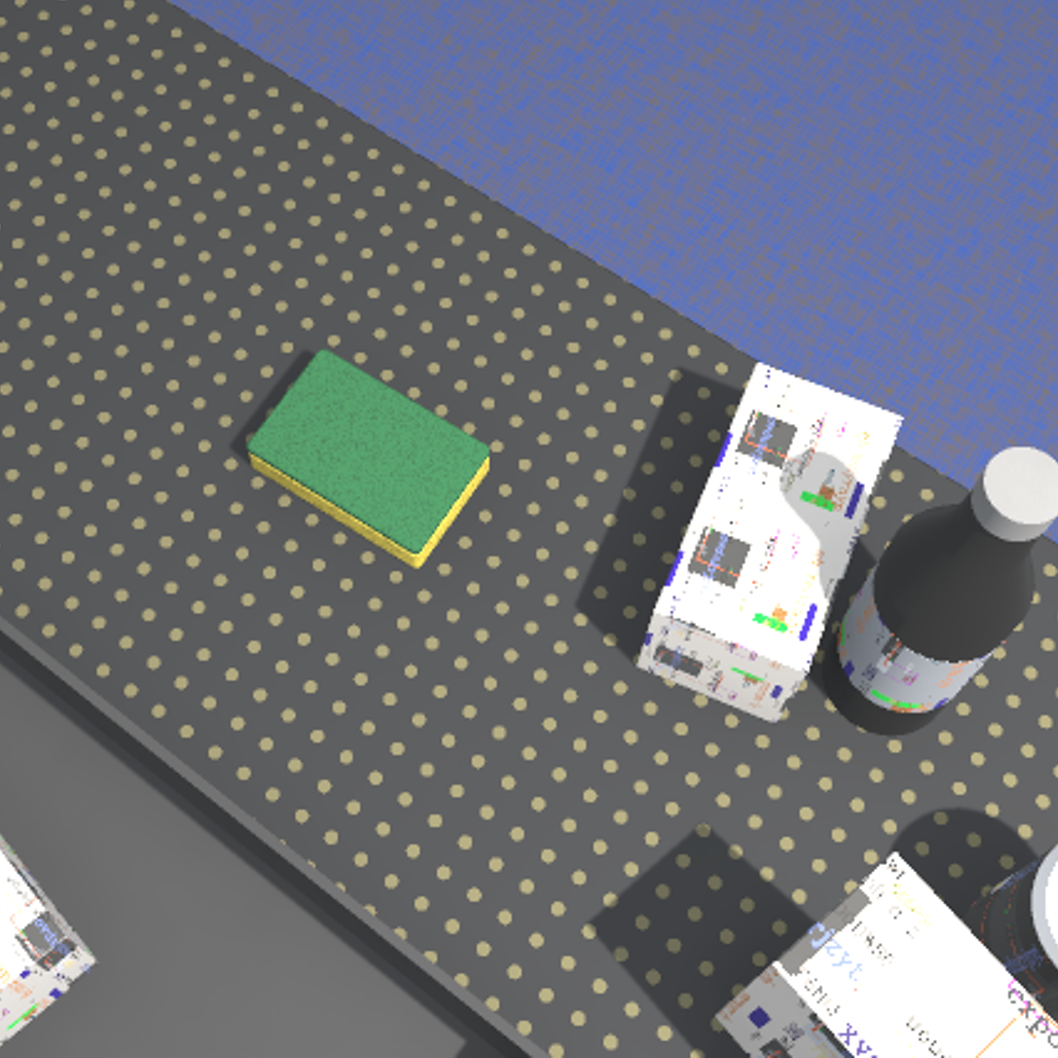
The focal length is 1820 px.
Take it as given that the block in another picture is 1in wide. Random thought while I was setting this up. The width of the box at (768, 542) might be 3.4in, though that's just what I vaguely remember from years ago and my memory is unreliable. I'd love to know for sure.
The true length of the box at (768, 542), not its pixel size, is 5.9in.
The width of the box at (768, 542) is 2.7in.
